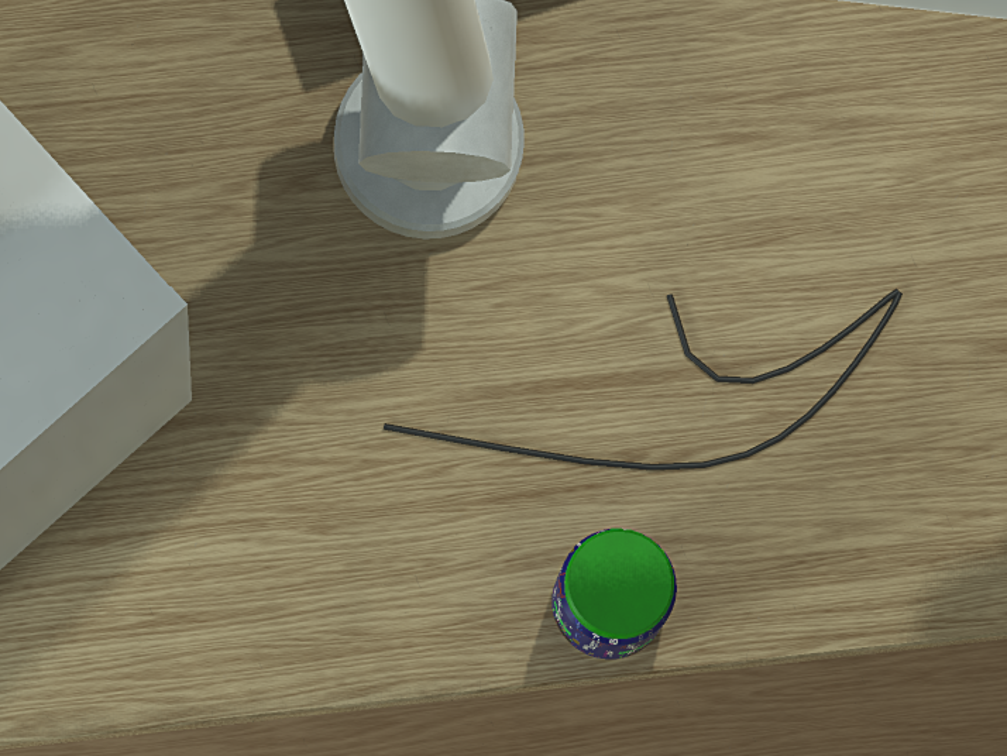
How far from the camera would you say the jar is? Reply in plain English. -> It's 11.6 ft away.
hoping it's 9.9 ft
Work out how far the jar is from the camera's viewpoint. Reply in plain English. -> Estimated at 11.6 ft.
